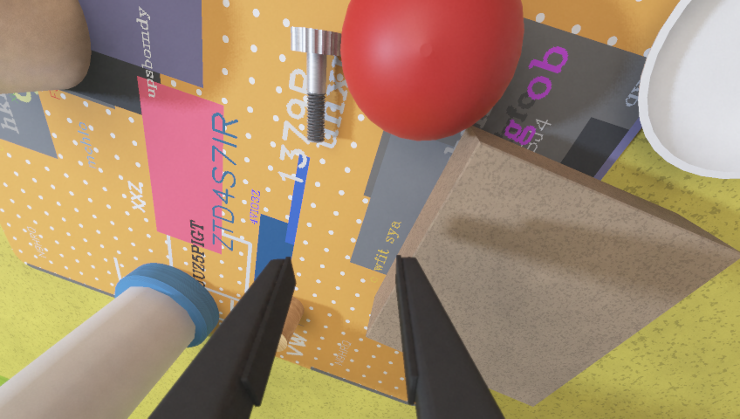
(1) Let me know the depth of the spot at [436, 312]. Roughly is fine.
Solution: 3 inches
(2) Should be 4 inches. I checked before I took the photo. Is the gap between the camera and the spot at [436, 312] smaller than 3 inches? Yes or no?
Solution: no
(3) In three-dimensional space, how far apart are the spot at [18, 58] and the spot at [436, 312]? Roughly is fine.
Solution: 13 inches
